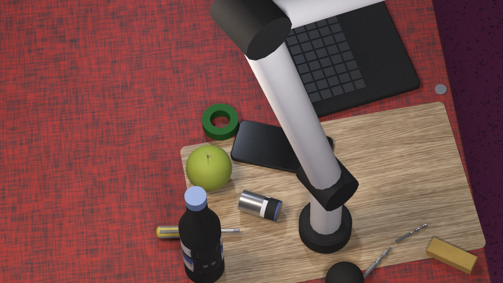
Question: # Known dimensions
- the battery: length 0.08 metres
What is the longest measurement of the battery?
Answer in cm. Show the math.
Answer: Real span = 8.0 cm, as given
There's nothing to calculate: the length is 8.0 cm.
